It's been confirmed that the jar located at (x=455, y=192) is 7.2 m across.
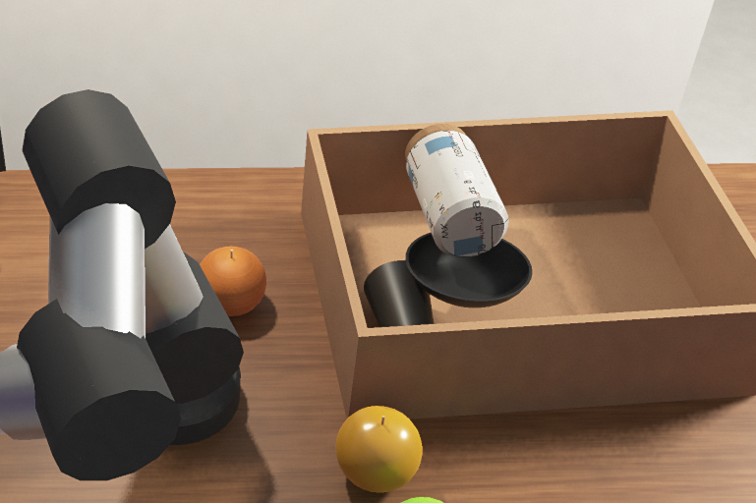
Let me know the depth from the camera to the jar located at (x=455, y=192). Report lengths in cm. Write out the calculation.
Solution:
7.2 m can't be right, so I'll go by the picture.
Real size ≈ 7.2 cm
Edge pixels: (419, 204), (489, 176)
Size in the image = √((489 - 419)² + (204 - 176)²) = 75 px
Focal length ≈ 1220 px
Distance = focal length × real size / size in the image = 1220 × 7.2 / 75 = 117.1 cm
